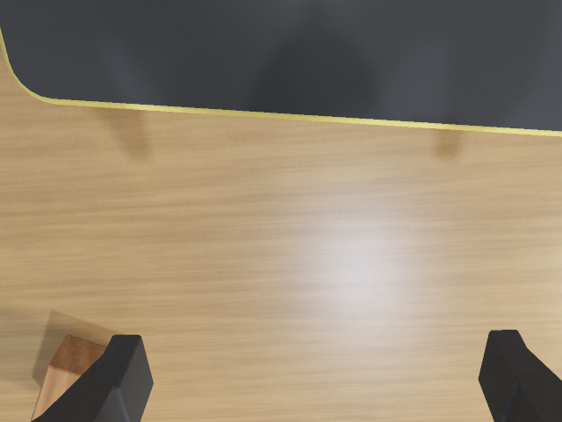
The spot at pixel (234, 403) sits 19.1 cm from the camera.
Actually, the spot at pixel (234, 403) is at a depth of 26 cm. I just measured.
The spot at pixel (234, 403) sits 26 cm from the camera.
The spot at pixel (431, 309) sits 21.8 cm from the camera.
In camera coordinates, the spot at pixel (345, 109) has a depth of 16 cm.
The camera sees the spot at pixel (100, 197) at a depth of 19.7 cm.
